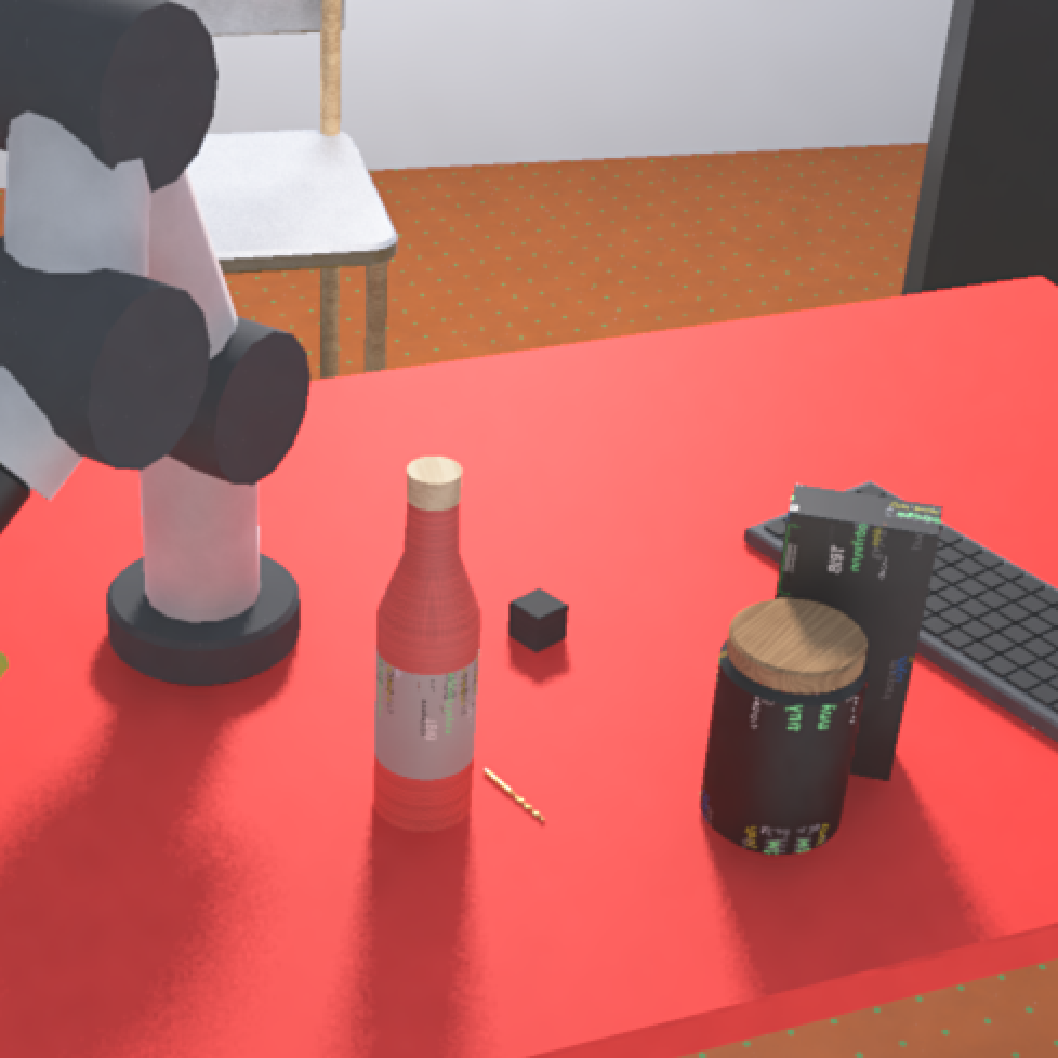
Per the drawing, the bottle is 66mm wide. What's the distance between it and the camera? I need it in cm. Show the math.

True span: about 6.6 cm (your figure)
Endpoints: (378, 643), (480, 646)
Apparent span = sqrt((480 - 378)^2 + (646 - 643)^2) = 102 px
Focal length: about 2040 px
Depth = focal length * true span / apparent span = 2040 * 6.6 / 102 = 132.0 cm
